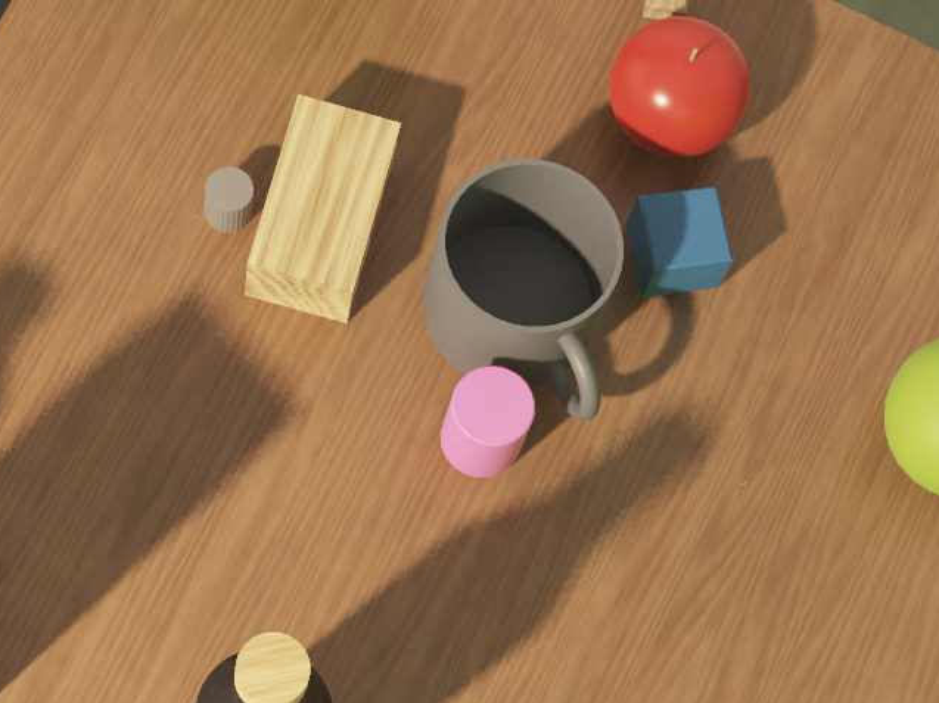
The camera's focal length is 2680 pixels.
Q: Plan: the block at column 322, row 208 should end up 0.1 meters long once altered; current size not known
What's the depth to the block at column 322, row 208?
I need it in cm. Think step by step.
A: Real size ≈ 10.3 cm
Endpoints: (293, 307), (349, 110)
Size in pixels = sqrt((349 - 293)^2 + (307 - 110)^2) = 205 px
Depth = focal length * real size / size in pixels = 2680 * 10.3 / 205 = 134.7 cm
